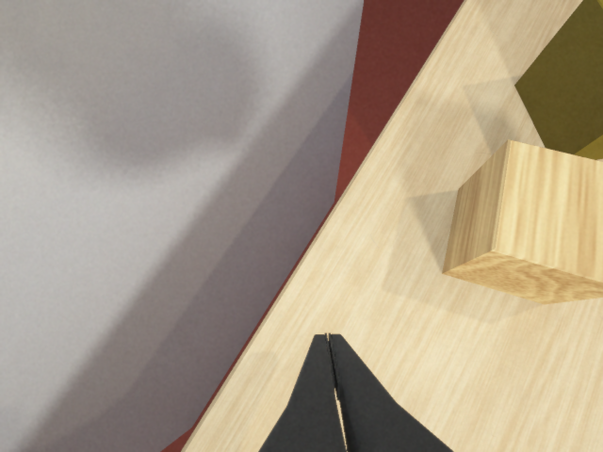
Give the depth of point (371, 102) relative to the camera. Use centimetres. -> Depth: 128.2 cm.
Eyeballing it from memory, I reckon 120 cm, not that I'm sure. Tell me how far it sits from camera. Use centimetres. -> Point (371, 102) sits about 128.2 cm away.
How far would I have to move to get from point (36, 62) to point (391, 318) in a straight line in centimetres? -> Around 21.1 cm.
